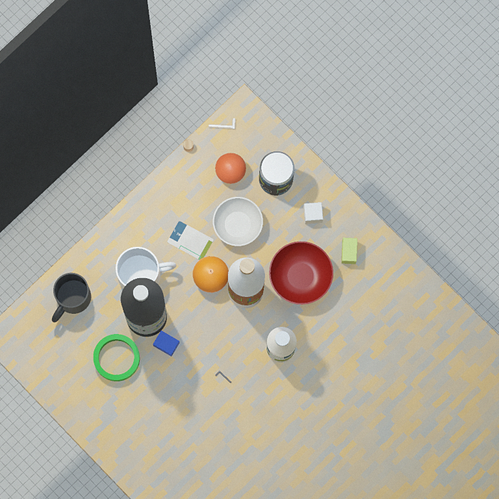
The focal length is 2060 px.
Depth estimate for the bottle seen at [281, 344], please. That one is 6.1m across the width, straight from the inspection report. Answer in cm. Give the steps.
6.1m can't be right, so I'll go by the picture.
True size ≈ 6.1 cm
Opposite edges: (266, 344), (295, 344)
Apparent size = 295 - 266 = 29 px
Distance = focal length · true size / apparent size = 2060 · 6.1 / 29 = 433.3 cm
